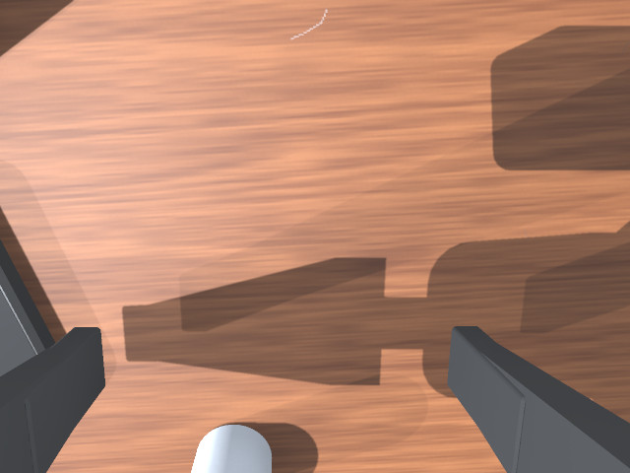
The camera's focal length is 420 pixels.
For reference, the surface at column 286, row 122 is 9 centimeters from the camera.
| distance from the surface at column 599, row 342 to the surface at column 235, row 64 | 10.6 centimeters |
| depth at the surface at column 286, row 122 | 9 centimeters |
